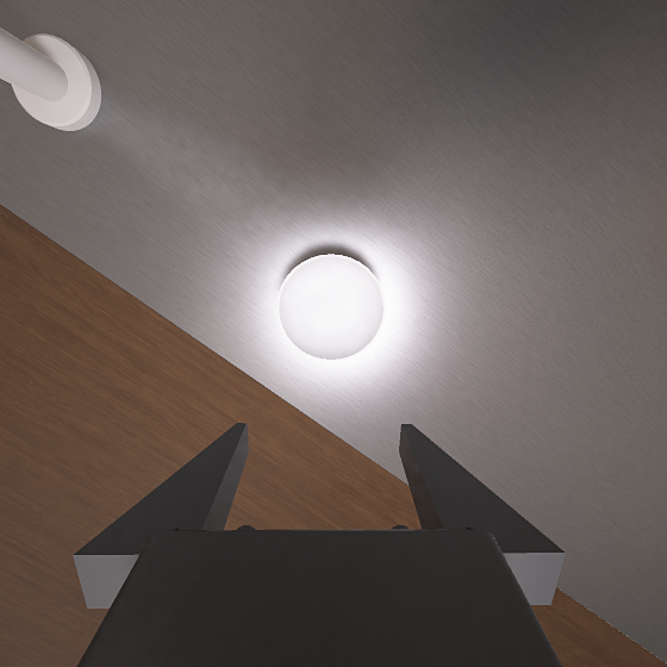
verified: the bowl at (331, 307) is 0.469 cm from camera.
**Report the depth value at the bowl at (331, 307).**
About 0.469 m, going by the photo. Is 0.469 cm a typo?

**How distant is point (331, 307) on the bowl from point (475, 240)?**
0.205 m

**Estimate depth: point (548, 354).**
Point (548, 354) sits about 0.489 m away.

